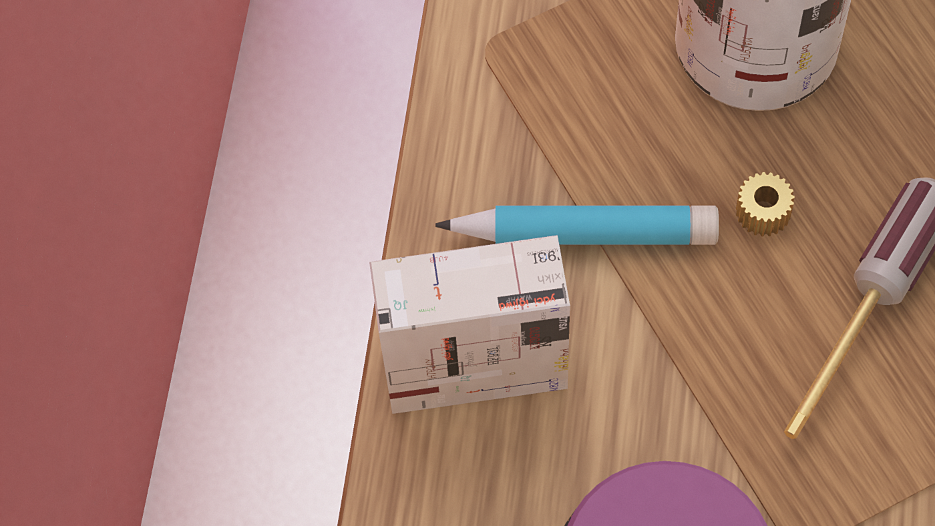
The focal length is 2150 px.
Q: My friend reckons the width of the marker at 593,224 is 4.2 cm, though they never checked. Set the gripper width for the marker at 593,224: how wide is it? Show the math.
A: Distance from the camera ≈ 92.6 cm
Edge pixels: (577, 205), (577, 243)
Size in pixels = 243 − 205 = 38 px
True size = distance from the camera × size in pixels ÷ focal length = 92.6 × 38 ÷ 2150 = 1.6 cm
